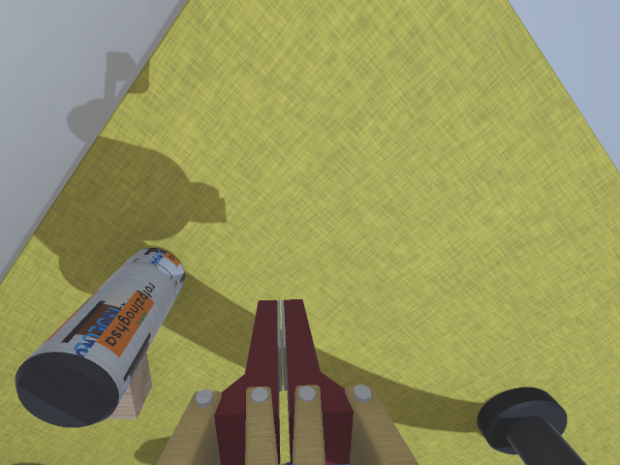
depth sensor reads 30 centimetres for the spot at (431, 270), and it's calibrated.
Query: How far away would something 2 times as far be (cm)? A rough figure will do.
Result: That comes to 60 centimetres.
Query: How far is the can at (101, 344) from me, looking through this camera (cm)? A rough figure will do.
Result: The distance between the lens and the can at (101, 344) is 15 centimetres.
